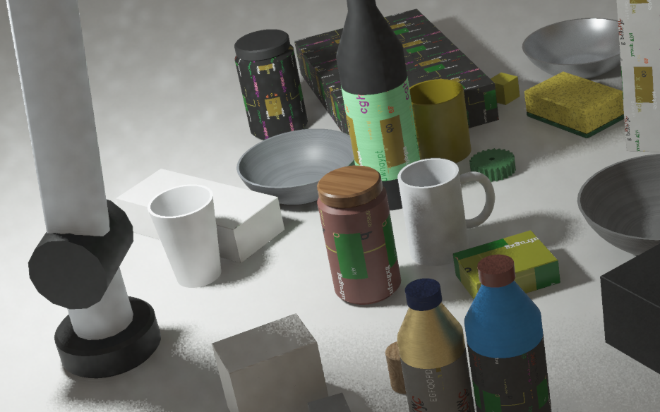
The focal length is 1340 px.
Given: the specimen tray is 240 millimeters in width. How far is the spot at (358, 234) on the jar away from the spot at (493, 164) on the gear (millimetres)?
296
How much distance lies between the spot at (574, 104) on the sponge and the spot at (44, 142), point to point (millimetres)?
689
